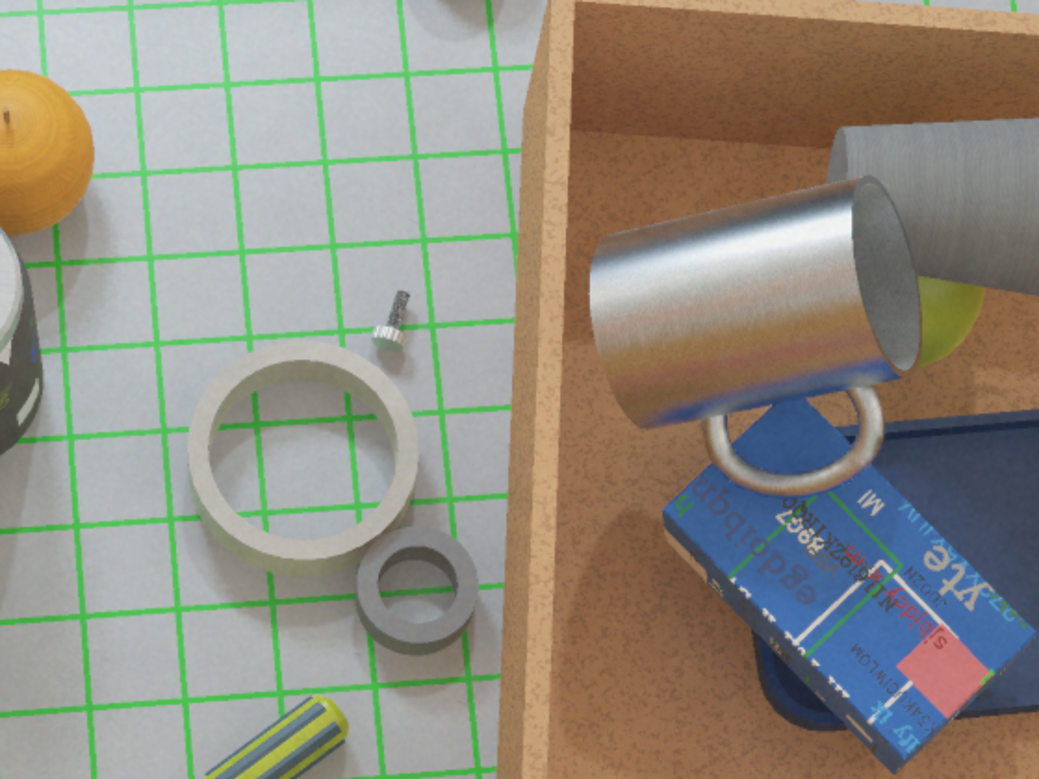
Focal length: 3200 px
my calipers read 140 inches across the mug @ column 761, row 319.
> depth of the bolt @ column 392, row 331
51.4 inches
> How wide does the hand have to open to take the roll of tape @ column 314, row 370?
3.6 inches
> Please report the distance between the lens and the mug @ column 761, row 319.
45.6 inches
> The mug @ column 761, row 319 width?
That 140 inches doesn't fit this picture. I'd estimate 4.8 inches.
